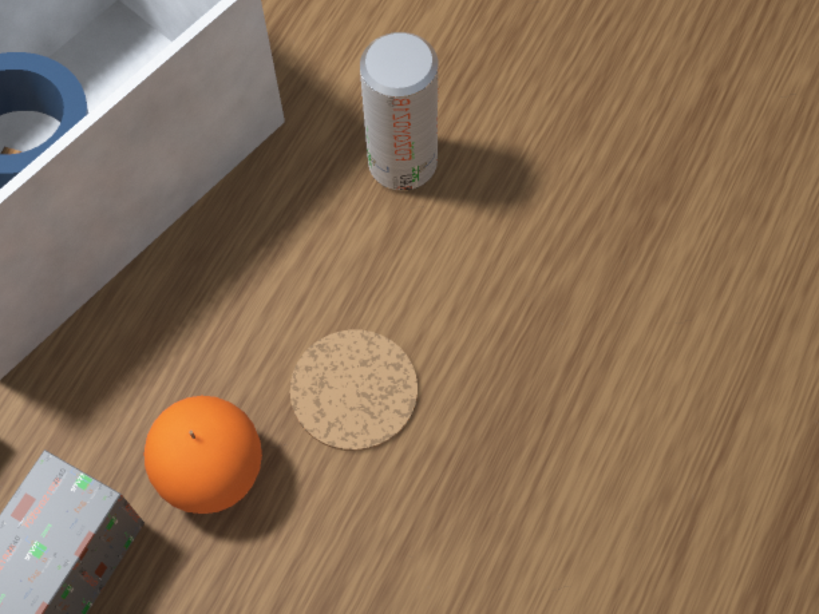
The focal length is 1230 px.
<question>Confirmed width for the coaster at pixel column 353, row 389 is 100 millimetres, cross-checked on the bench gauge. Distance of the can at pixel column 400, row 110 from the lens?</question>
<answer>About 938 millimetres</answer>
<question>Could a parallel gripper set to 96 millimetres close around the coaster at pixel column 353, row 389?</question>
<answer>Nope</answer>
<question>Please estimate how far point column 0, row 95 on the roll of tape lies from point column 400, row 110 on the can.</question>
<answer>About 337 millimetres</answer>
